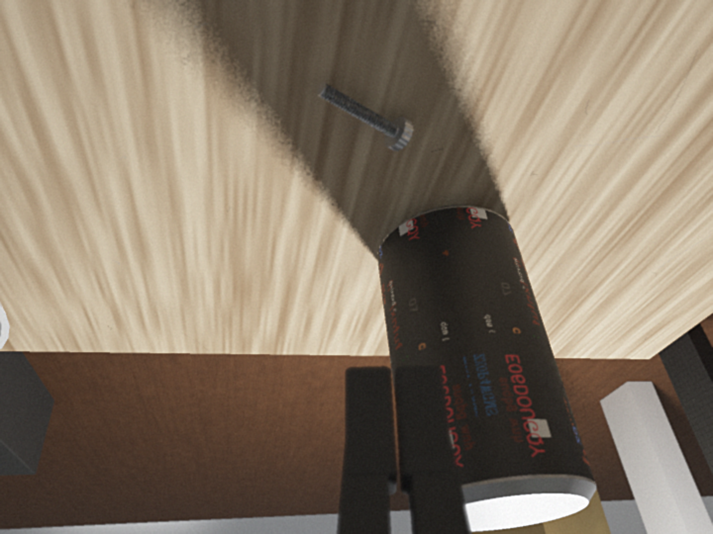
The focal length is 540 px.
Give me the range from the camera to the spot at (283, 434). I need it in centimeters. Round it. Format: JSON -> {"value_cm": 270}
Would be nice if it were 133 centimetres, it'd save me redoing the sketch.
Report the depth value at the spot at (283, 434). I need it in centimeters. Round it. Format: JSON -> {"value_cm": 270}
